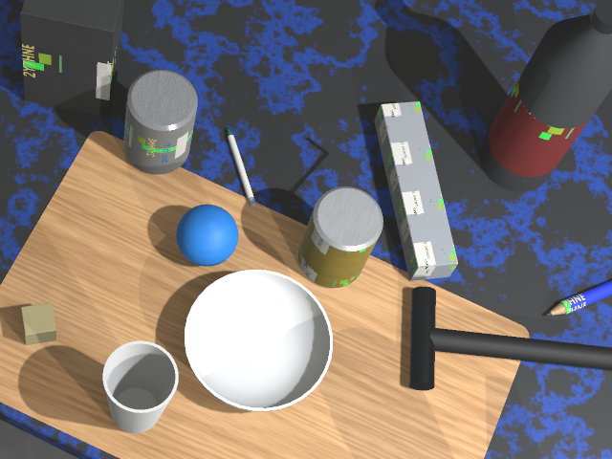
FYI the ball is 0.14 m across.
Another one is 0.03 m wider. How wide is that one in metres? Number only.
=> 0.17
